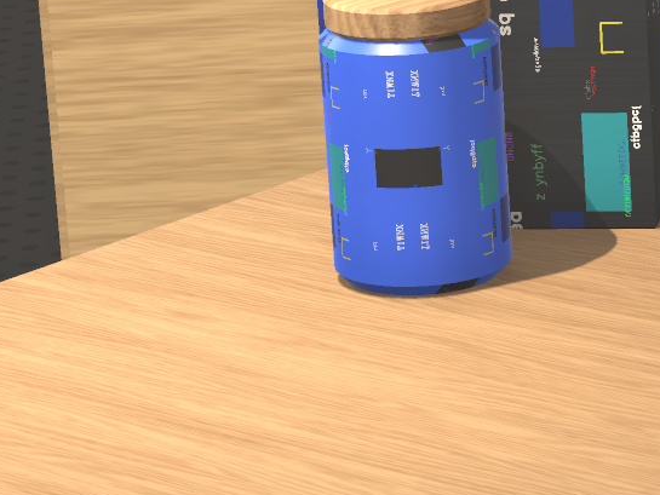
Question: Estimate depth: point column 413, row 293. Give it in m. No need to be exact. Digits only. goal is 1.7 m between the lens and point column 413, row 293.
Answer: 1.9

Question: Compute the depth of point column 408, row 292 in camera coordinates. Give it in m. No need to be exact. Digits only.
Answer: 1.9

